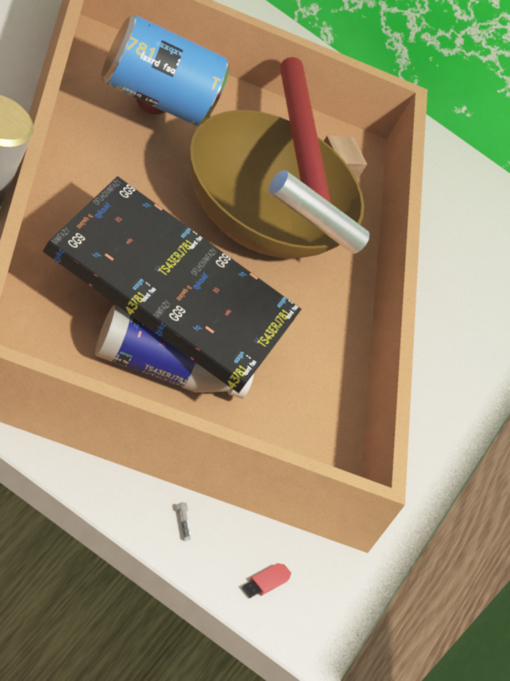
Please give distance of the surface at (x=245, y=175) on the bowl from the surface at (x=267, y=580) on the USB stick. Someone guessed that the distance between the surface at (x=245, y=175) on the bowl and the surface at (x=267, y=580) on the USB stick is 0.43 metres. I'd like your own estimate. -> 0.51 metres
